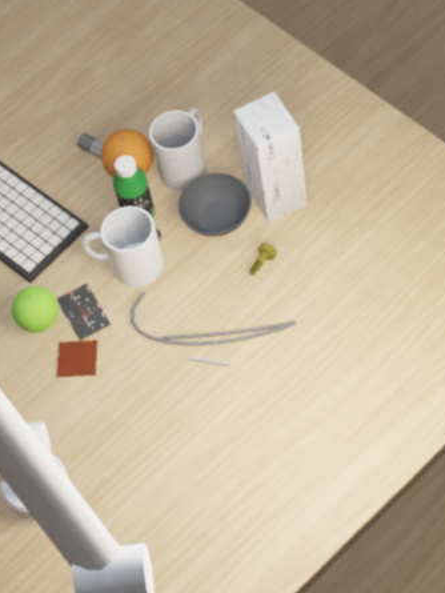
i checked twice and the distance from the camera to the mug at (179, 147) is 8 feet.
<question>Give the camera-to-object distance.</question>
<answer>8 feet.</answer>
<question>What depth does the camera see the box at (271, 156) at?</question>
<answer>7.3 feet.</answer>
